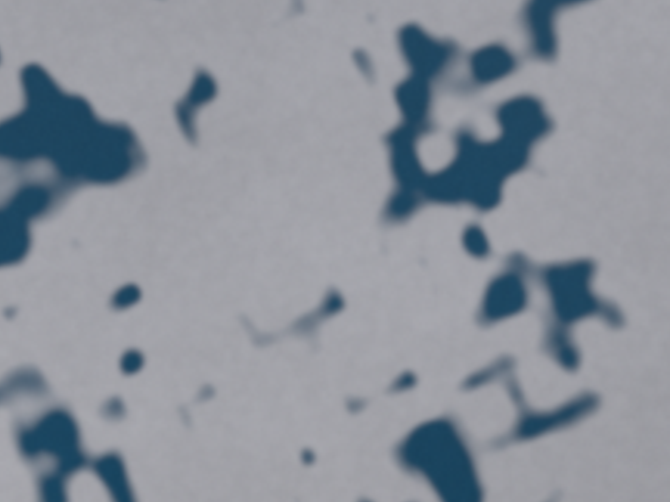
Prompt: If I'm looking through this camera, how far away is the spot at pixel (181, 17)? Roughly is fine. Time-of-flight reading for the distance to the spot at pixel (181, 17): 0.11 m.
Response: 0.11 m.

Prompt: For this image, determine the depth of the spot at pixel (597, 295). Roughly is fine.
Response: 0.11 m.

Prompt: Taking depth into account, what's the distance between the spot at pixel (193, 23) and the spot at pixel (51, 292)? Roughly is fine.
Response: 0.02 m.

